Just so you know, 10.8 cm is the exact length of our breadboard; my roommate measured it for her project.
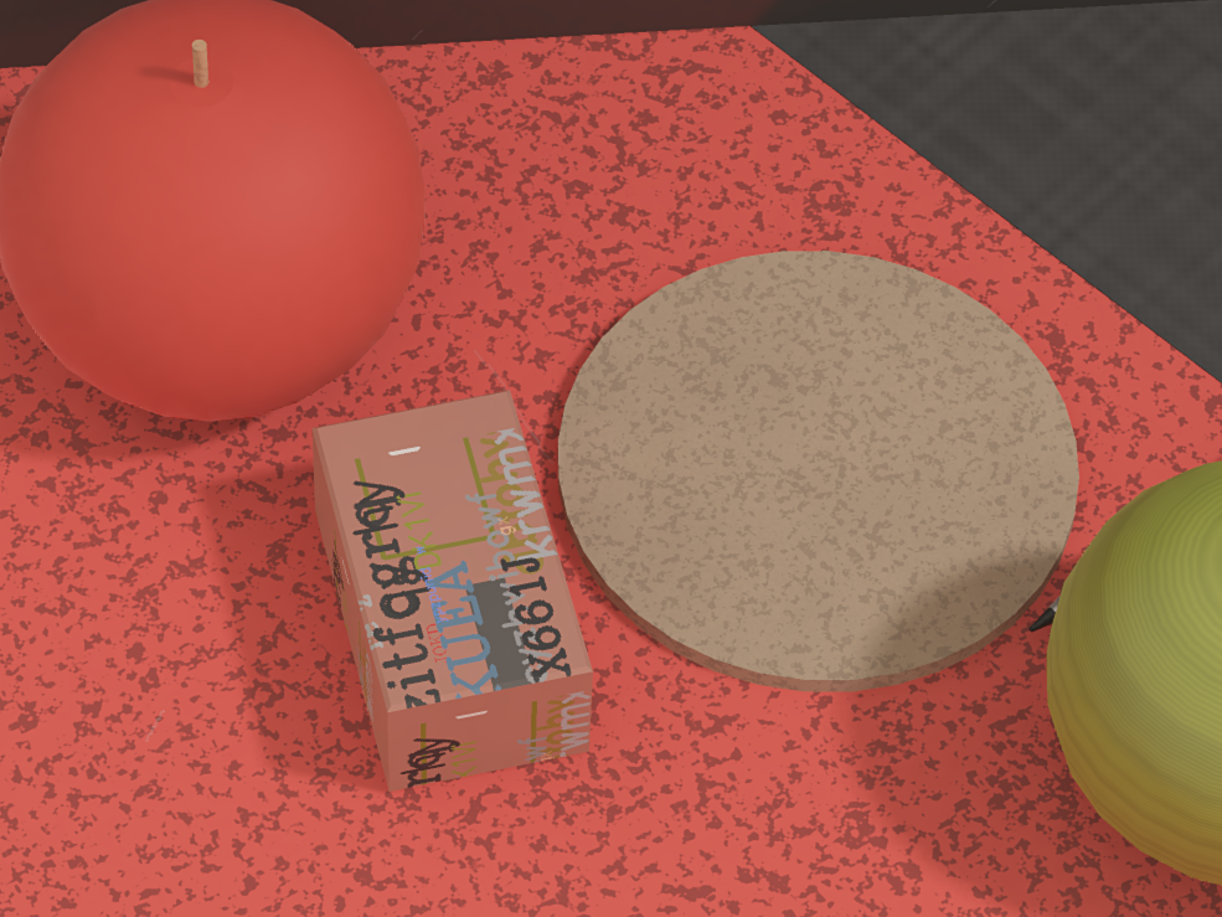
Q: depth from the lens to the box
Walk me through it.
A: Actual size ≈ 6.6 cm
Edge pixels: (406, 410), (500, 768)
Apparent size = √((500 − 406)² + (768 − 410)²) = 370 px
Focal length ≈ 4950 px
Distance from the camera = focal length × actual size / apparent size = 4950 × 6.6 / 370 = 88.3 cm
